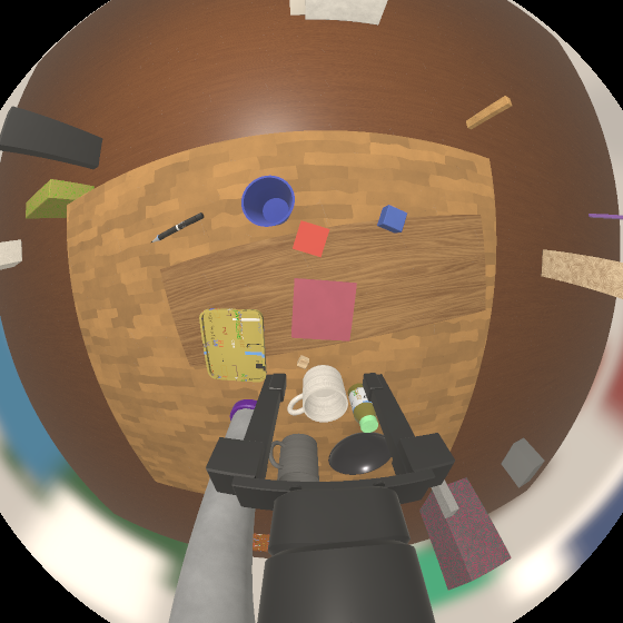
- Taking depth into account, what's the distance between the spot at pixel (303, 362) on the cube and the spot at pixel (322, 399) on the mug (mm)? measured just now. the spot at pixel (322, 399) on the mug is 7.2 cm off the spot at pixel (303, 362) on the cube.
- 72 mm.
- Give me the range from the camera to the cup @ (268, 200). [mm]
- About 256 mm.
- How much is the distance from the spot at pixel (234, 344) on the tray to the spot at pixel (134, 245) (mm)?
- About 218 mm.
